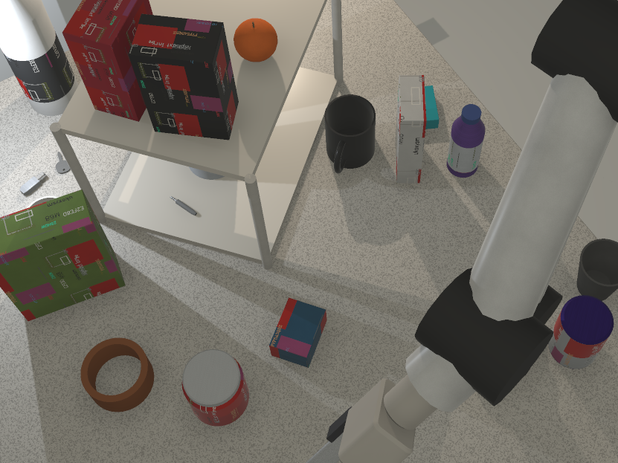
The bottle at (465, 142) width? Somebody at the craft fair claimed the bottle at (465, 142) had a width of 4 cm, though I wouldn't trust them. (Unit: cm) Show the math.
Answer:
Distance from the camera ≈ 147.7 cm
Edge pixels: (450, 137), (482, 143)
Size in pixels = √((482 − 450)² + (143 − 137)²) = 33 px
Focal length ≈ 940 px
Real size = distance from the camera × size in pixels / focal length = 147.7 × 33 / 940 = 5.2 cm
